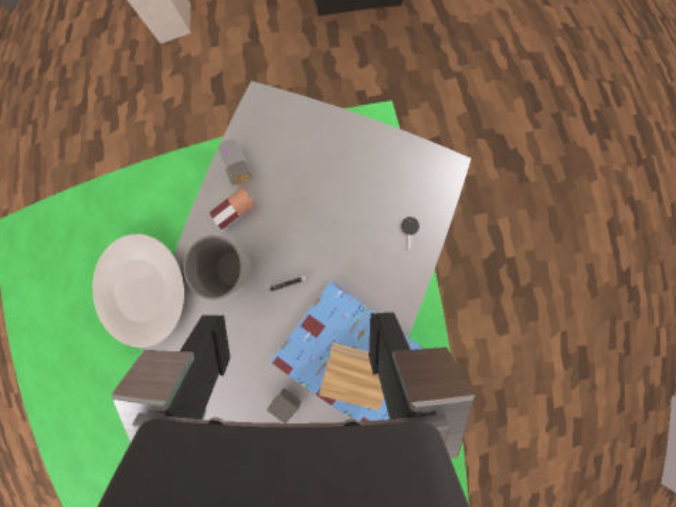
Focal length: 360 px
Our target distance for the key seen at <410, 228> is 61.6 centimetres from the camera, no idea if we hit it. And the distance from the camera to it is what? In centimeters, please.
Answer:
51.1
